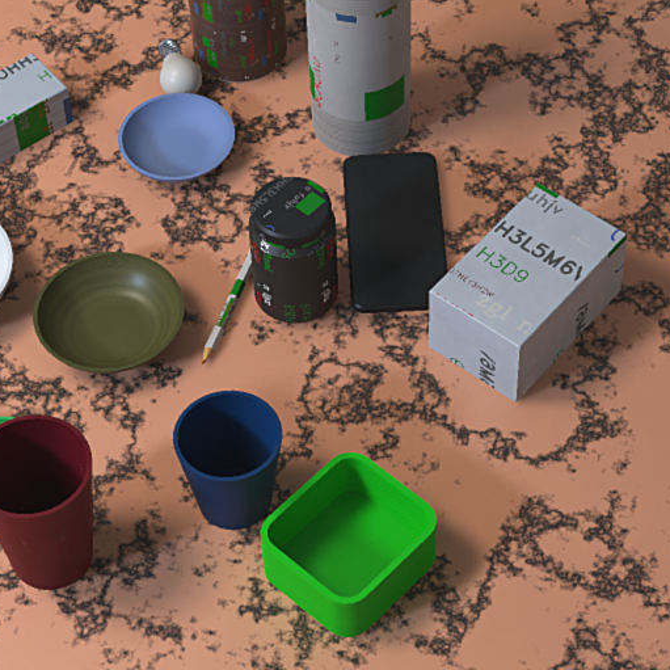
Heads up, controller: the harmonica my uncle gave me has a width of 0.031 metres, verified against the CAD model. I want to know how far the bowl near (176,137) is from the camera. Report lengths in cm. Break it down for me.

True size ≈ 8.7 cm
Opposite edges: (118, 137), (234, 137)
Size in the image = 234 − 118 = 116 px
Focal length ≈ 2170 px
Distance from the camera = focal length × true size / size in the image = 2170 × 8.7 / 116 = 162.8 cm
